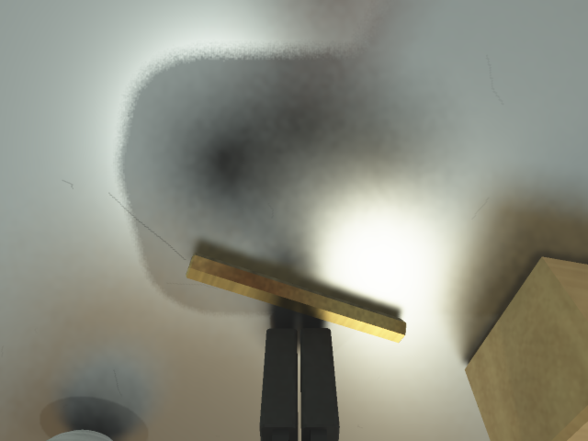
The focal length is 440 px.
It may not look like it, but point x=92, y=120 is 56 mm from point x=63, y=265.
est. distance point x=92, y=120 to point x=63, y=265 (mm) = 56
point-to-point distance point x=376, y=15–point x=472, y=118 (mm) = 38
